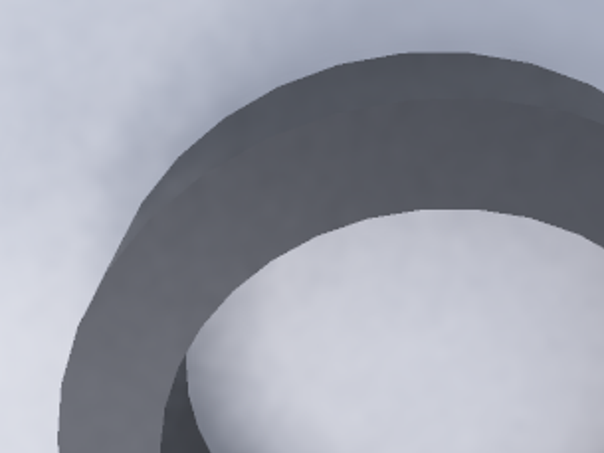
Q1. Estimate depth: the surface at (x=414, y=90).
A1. 4.7 inches

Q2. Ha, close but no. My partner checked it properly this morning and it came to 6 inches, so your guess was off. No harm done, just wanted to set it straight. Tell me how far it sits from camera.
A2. 6 inches

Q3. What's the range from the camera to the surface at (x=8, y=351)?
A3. 8 inches

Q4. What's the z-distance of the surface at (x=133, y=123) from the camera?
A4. 7.2 inches

